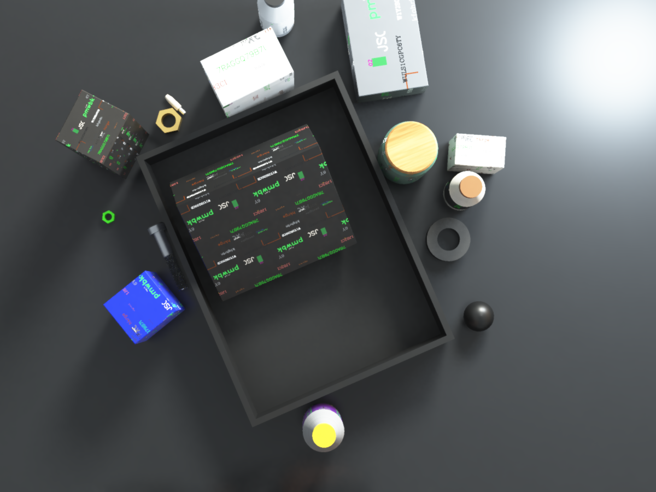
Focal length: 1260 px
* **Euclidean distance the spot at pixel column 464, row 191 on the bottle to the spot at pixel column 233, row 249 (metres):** 0.32
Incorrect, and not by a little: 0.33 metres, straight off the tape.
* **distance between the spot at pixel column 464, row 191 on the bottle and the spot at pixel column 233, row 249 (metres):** 0.33
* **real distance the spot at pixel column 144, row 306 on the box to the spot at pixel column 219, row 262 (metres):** 0.12
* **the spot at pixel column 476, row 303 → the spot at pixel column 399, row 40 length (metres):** 0.39
